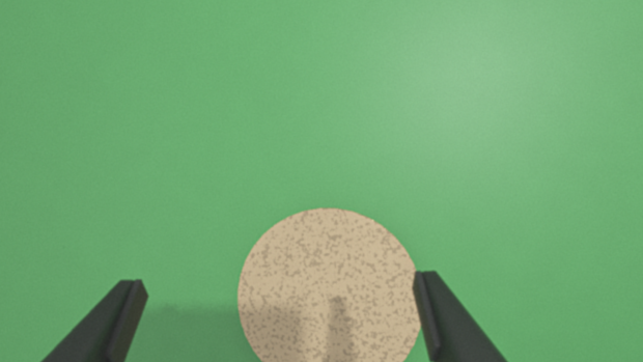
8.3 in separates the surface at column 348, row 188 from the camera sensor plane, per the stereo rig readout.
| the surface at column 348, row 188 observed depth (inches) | 8.3 |
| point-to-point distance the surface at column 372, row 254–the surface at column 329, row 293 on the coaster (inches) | 1.2 |
